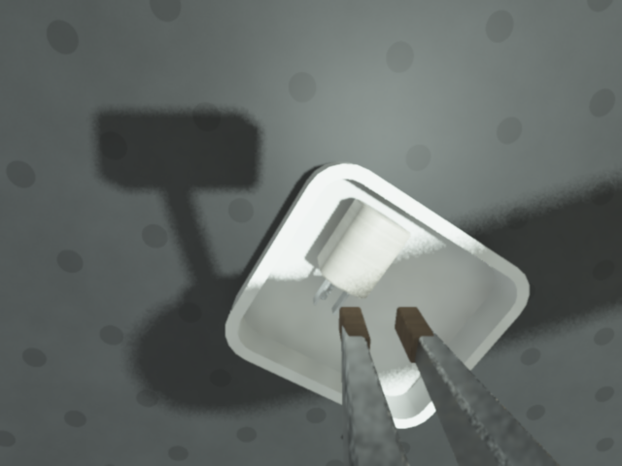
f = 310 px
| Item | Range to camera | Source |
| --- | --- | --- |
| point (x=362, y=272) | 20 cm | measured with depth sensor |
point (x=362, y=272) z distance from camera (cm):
20
